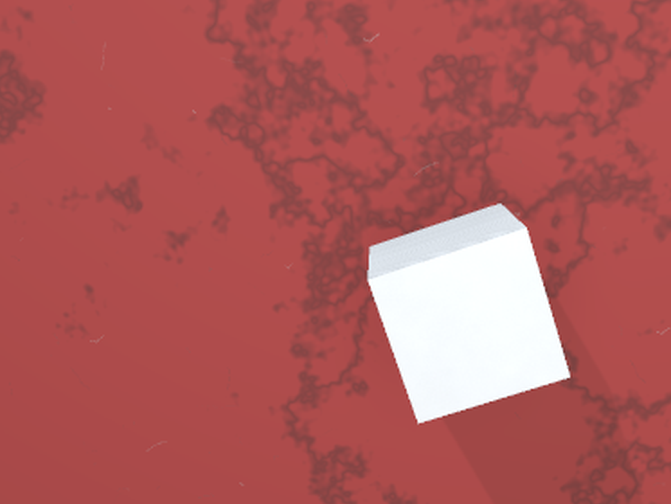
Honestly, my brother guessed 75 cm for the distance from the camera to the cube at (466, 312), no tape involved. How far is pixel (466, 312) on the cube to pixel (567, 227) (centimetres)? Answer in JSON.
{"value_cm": 8.1}
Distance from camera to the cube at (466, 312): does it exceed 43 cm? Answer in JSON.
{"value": false}
